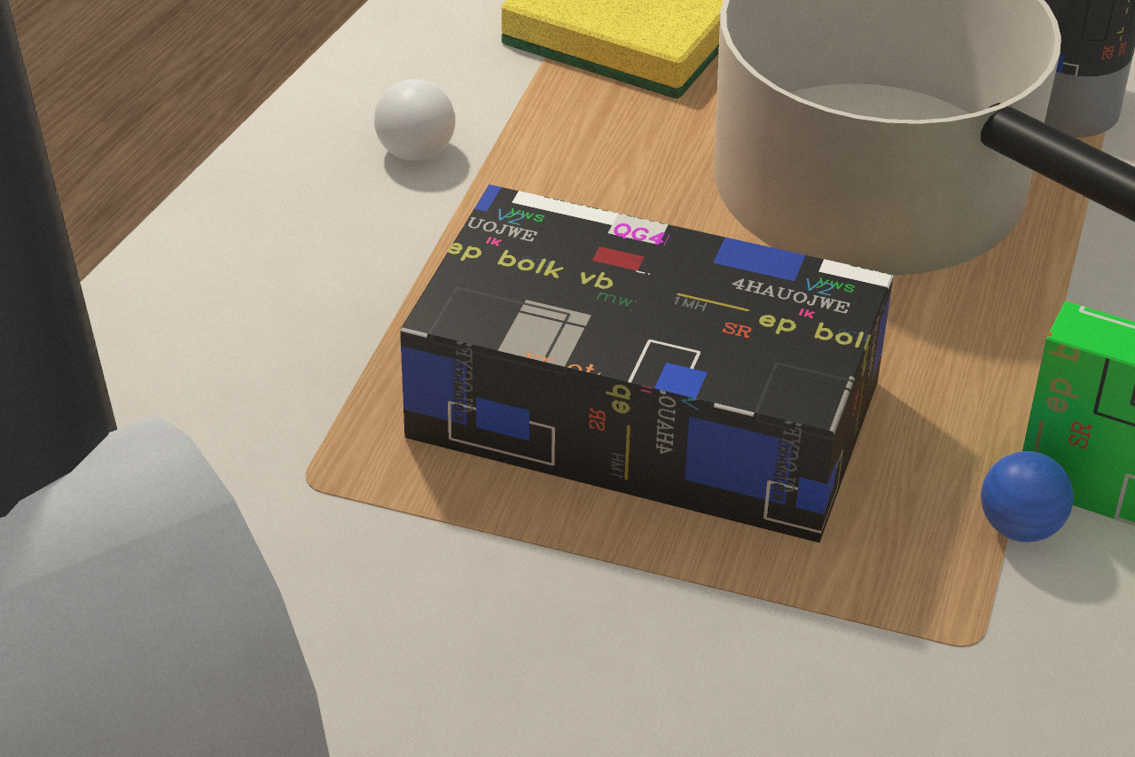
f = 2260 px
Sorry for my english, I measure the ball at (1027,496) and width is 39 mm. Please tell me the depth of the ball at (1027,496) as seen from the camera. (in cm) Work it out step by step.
Physical size: about 3.9 cm (from the question)
Opposite edges: (994, 464), (1059, 529)
Apparent size = sqrt((1059 - 994)^2 + (529 - 464)^2) = 92 px
Depth = focal length * physical size / apparent size = 2260 * 3.9 / 92 = 95.8 cm
